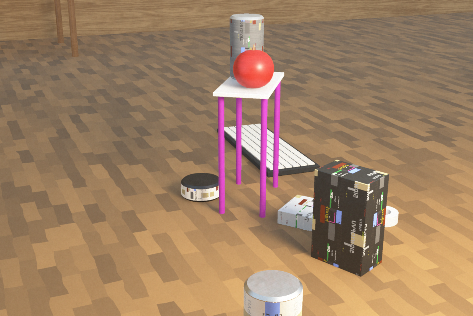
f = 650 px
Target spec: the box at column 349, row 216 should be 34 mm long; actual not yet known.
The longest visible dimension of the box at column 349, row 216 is 173 mm.
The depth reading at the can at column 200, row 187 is 1316 mm.
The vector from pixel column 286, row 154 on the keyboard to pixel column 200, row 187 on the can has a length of 317 mm.
